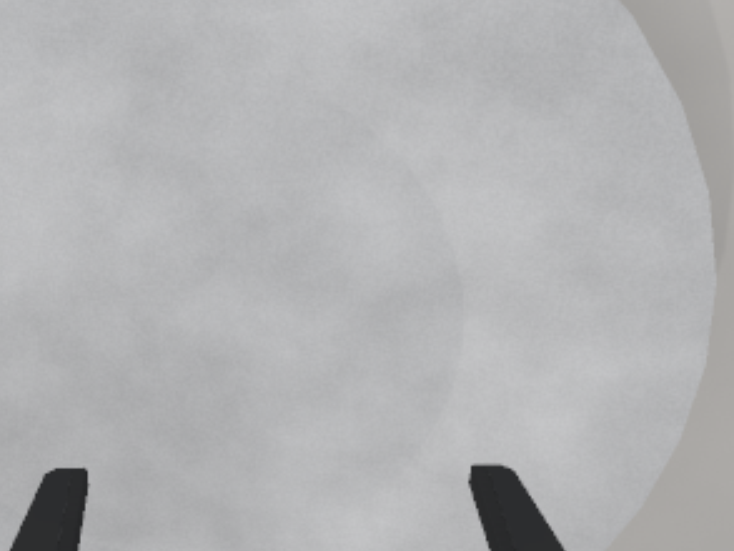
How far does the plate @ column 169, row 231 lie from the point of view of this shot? approx. 218 mm
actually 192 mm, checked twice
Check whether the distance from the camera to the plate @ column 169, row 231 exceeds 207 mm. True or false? false
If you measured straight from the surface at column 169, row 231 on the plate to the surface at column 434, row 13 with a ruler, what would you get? approx. 68 mm
